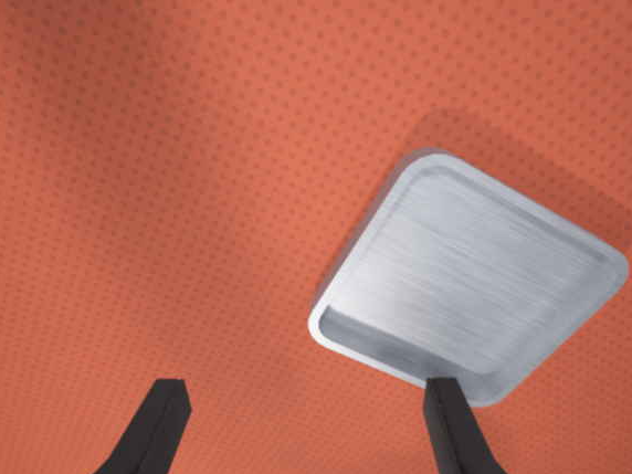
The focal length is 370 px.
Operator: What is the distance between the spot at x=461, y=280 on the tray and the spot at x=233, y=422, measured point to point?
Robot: About 9.2 in.
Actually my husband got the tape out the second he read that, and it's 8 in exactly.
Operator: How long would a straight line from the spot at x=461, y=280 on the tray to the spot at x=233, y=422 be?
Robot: 8 in.
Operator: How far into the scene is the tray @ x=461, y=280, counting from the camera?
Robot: About 8.6 in.
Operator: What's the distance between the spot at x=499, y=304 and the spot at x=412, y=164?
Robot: About 4.5 in.
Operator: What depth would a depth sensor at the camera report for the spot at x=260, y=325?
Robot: About 9.6 in.
